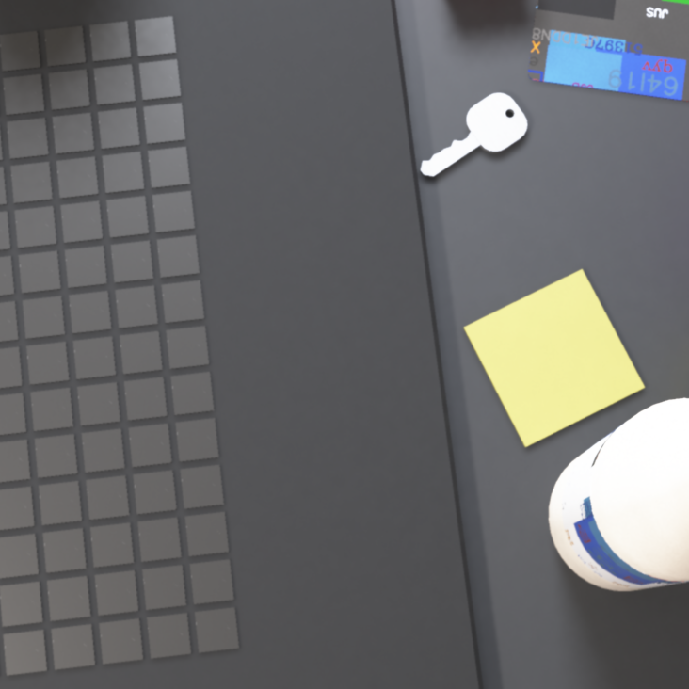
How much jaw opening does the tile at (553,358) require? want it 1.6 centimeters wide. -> 5.5 centimeters
